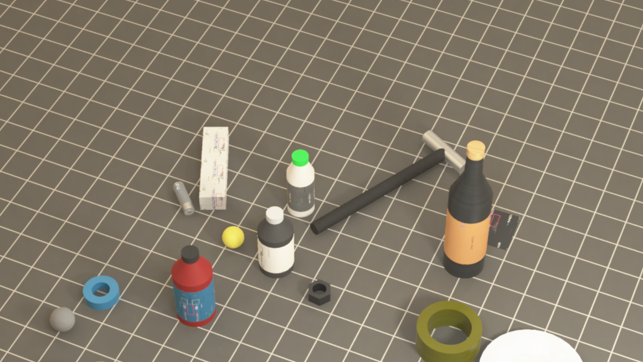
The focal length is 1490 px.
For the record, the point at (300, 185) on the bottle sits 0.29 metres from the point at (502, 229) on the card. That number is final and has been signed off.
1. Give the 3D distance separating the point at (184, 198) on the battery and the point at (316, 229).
0.19 metres.
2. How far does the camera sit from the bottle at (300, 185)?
2.04 metres.
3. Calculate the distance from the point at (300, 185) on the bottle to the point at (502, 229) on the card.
0.29 metres.
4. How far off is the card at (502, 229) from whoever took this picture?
2.07 metres.
